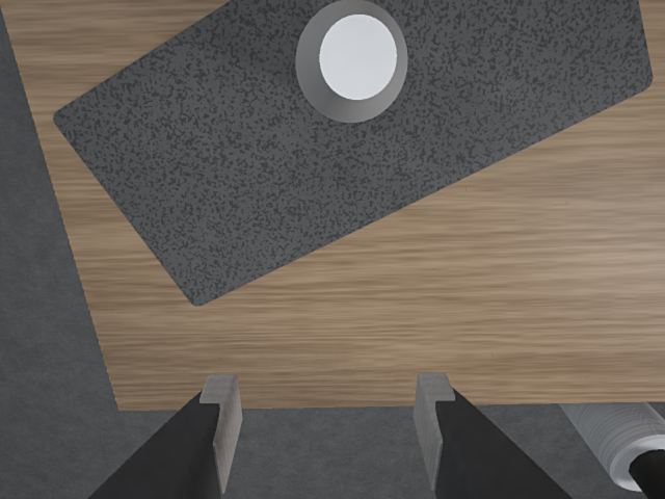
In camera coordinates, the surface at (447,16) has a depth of 29.6 centimetres.
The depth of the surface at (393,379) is 42.9 centimetres.
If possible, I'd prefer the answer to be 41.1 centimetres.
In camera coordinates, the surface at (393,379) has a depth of 42.9 centimetres.
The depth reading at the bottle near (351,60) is 15.5 centimetres.
